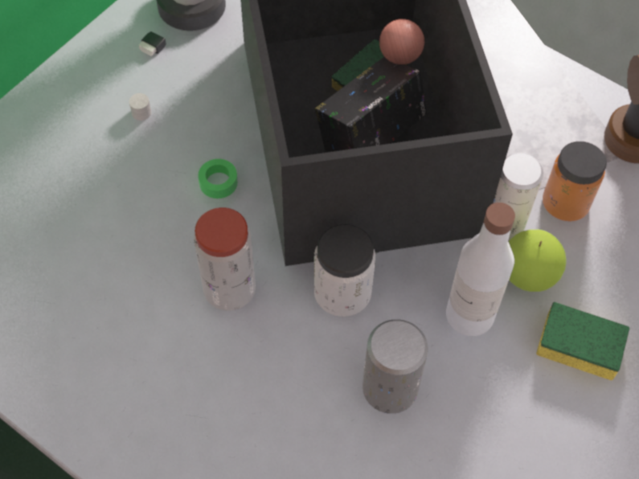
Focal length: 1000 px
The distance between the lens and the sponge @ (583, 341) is 118.8 centimetres.
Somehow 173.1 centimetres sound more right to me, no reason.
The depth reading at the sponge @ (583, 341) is 118.8 centimetres.
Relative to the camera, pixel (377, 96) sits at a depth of 125.6 centimetres.
